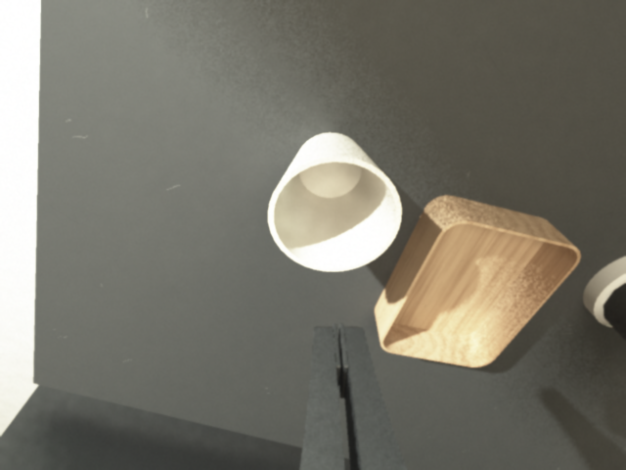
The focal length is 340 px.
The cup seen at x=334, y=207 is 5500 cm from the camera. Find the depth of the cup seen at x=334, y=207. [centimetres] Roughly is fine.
That 5500 cm doesn't fit this picture. I'd estimate 28 cm.
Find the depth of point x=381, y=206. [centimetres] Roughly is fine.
24 cm
